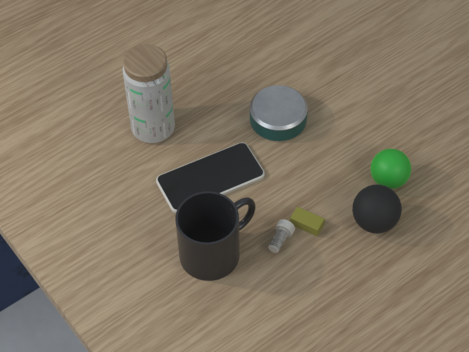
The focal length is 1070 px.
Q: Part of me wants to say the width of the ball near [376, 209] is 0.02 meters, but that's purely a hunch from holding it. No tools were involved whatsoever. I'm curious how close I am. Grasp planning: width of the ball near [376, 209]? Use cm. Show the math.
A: Distance from the camera ≈ 143.9 cm
Endpoints: (352, 209), (401, 209)
Apparent size = 401 − 352 = 49 px
True size = distance from the camera × apparent size / focal length = 143.9 × 49 / 1070 = 6.6 cm
